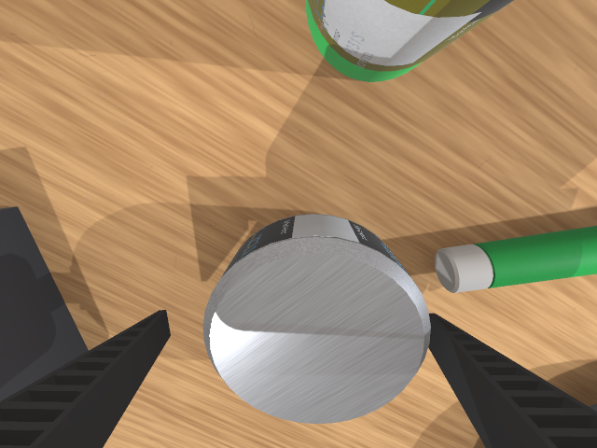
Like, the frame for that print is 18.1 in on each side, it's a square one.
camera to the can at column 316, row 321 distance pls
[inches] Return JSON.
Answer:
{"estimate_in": 3.3}
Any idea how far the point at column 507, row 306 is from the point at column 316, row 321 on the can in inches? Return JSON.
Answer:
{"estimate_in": 4.1}
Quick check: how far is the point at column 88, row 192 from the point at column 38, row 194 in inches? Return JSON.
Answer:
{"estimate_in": 0.9}
